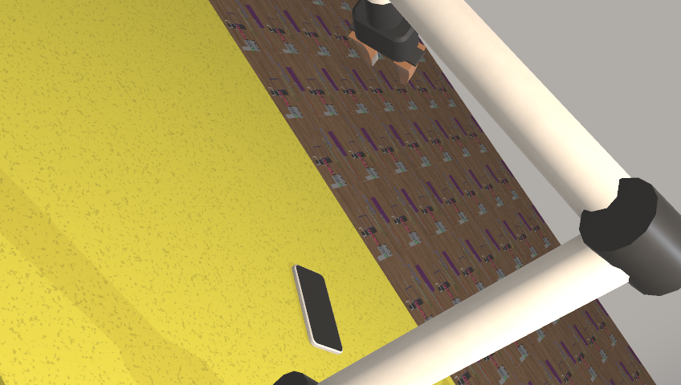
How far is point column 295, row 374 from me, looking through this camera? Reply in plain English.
98.8 centimeters.
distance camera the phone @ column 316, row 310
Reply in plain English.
Roughly 131.5 centimeters.
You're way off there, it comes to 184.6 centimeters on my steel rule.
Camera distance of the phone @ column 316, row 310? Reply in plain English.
Depth: 184.6 centimeters.
